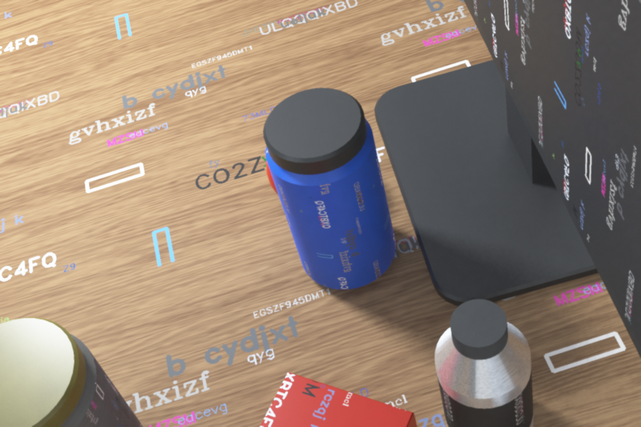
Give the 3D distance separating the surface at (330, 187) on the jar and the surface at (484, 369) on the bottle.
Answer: 14.8 centimetres
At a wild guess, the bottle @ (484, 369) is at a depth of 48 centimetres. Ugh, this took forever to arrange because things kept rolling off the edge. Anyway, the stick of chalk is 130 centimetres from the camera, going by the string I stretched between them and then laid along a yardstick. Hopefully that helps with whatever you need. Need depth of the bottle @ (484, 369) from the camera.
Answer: 51.8 centimetres
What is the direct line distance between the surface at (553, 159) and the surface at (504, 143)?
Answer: 15.6 centimetres
